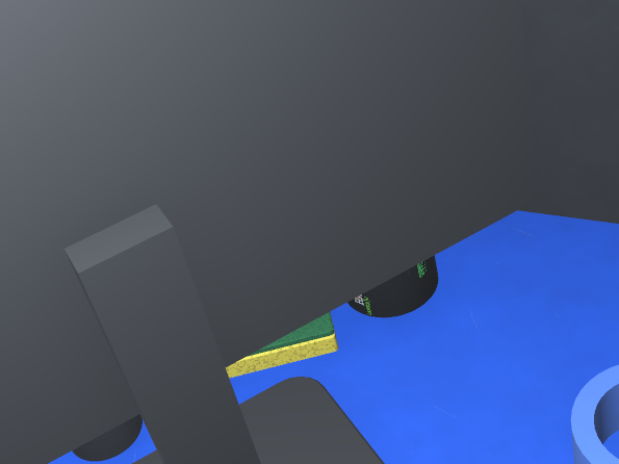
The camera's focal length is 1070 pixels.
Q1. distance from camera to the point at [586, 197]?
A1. Around 1206 millimetres.

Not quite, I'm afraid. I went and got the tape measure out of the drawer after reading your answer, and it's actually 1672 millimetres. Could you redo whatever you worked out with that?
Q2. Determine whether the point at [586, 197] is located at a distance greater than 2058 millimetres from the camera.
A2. No.

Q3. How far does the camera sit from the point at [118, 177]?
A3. Around 790 millimetres.

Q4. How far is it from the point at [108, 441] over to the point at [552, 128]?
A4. Around 836 millimetres.

